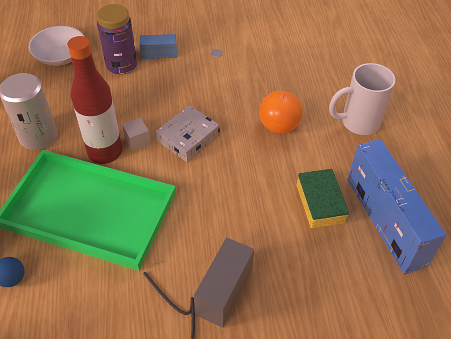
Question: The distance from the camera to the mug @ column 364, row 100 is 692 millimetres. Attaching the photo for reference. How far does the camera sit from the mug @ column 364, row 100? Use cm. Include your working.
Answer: Depth ≈ 69.2 cm (as stated)
There's nothing to calculate: the depth is 69.2 cm.
